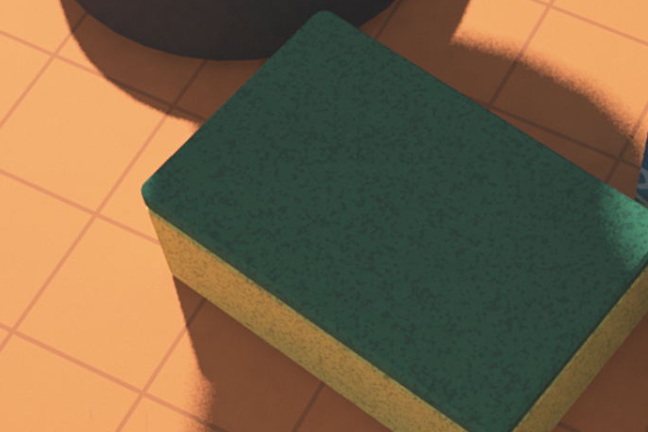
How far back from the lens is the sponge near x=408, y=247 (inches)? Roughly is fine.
13 inches
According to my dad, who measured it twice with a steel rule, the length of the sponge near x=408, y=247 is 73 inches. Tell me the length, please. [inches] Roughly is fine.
73 inches can't be right. It looks like about 5 inches.
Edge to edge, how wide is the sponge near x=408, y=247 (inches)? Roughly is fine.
3 inches
